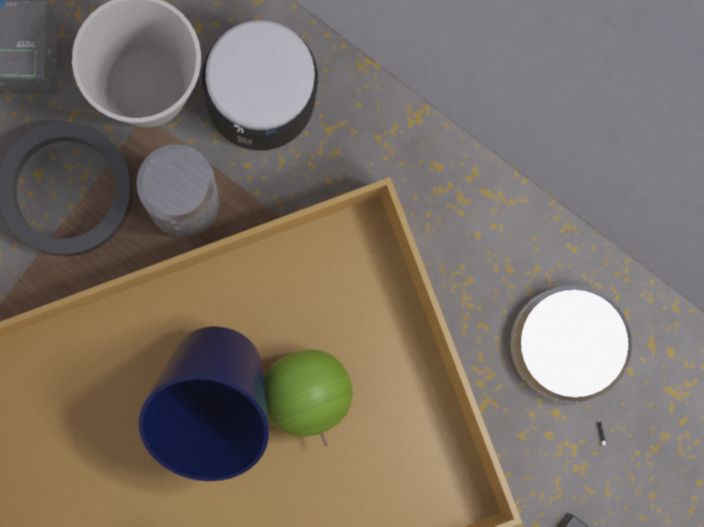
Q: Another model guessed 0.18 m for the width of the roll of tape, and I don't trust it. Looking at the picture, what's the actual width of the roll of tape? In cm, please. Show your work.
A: Depth ≈ 134.0 cm
Endpoints: (16, 141), (112, 236)
Size in the image = √((112 - 16)² + (236 - 141)²) = 135 px
Focal length ≈ 1810 px
Actual size = depth · size in the image / focal length = 134.0 · 135 / 1810 = 10.0 cm
